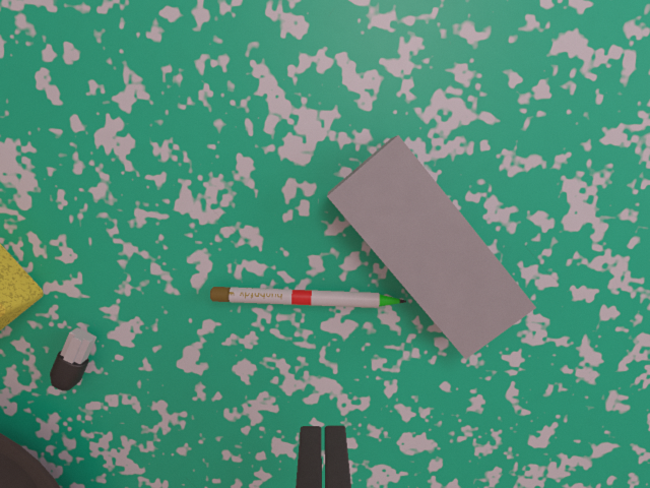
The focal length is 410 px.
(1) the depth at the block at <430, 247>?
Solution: 18.7 centimetres
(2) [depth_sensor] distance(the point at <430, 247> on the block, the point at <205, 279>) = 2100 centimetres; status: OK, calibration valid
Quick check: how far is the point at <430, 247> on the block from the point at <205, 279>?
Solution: It looks closer to 11.8 centimetres, so I'd double-check that 2100 centimetres.
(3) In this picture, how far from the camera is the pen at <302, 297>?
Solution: 21 centimetres
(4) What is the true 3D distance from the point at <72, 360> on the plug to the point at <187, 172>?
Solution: 11.8 centimetres
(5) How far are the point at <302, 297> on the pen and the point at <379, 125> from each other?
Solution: 9.5 centimetres
